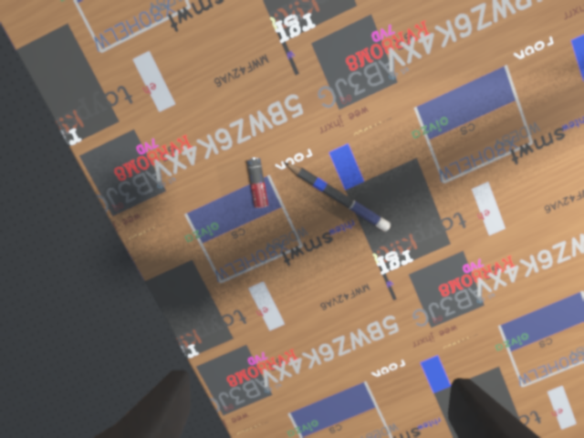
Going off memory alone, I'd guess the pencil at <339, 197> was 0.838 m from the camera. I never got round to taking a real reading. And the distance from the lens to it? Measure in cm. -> 39.9 cm
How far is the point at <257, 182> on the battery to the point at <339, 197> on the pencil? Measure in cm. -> 8.6 cm
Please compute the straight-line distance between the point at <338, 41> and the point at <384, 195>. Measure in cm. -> 16.2 cm
